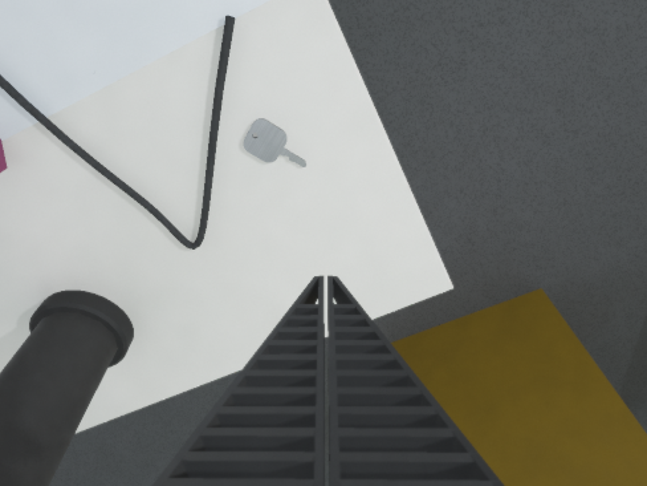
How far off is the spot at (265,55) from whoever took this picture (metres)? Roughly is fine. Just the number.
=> 0.28
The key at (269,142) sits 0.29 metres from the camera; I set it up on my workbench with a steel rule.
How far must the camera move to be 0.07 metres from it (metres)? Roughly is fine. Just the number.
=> 0.22
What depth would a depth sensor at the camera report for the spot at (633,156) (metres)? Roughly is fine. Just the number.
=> 0.96
